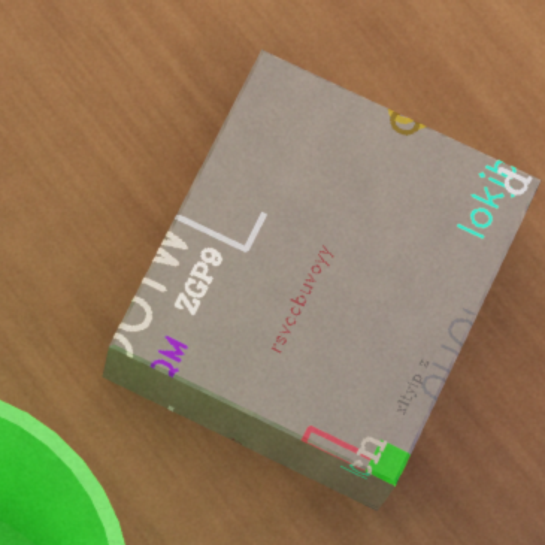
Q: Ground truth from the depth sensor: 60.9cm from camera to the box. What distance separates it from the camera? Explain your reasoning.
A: Distance from the camera: about 60.9 cm (from the question)
No estimate is needed, so the answer is 60.9 cm.
